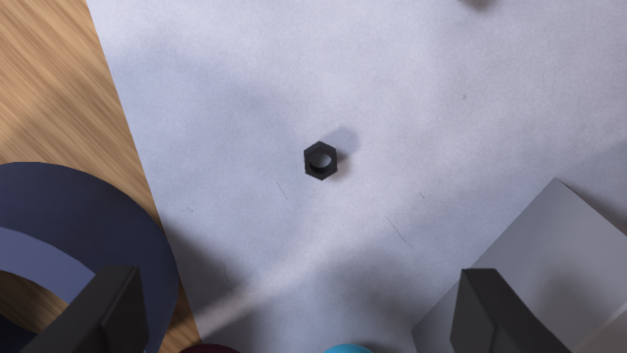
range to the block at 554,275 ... 17 cm.
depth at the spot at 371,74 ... 18 cm.
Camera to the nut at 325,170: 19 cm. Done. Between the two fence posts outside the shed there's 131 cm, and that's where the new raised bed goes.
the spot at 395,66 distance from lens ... 18 cm.
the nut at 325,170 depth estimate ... 19 cm.
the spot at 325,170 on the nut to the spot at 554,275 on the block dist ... 9 cm.
